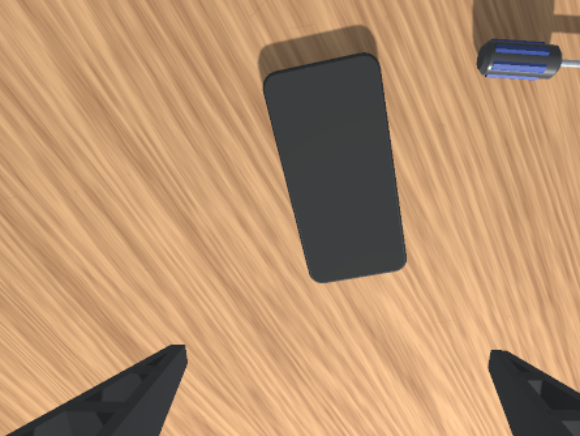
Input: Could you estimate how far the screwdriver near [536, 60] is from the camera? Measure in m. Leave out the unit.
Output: 0.231
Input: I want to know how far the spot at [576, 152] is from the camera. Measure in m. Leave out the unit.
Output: 0.265
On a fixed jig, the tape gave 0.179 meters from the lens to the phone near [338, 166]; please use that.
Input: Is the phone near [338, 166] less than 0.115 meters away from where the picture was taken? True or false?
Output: False.
